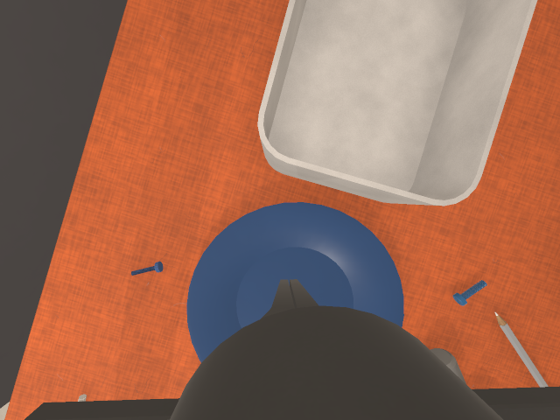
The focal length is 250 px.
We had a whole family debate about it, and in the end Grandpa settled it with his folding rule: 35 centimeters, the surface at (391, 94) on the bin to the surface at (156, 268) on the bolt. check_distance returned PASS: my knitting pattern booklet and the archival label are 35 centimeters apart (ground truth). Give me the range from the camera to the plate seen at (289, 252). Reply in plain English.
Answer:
The plate seen at (289, 252) is at a depth of 30 centimeters.
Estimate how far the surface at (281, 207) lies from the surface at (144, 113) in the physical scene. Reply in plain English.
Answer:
The direct distance between the surface at (144, 113) and the surface at (281, 207) works out to 20 centimeters.
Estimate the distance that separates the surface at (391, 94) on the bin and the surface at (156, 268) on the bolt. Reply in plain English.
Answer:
The segment joining the surface at (391, 94) on the bin and the surface at (156, 268) on the bolt has a length of 35 centimeters.
